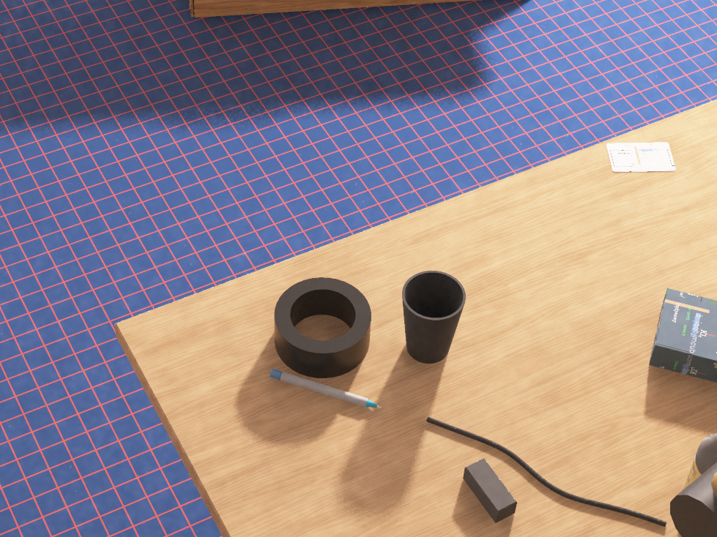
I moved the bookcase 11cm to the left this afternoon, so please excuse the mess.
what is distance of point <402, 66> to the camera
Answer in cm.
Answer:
About 321cm.
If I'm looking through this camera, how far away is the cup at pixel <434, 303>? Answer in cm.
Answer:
About 172cm.
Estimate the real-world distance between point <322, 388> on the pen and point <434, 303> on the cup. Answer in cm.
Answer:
About 17cm.
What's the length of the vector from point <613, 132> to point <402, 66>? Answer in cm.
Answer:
About 48cm.
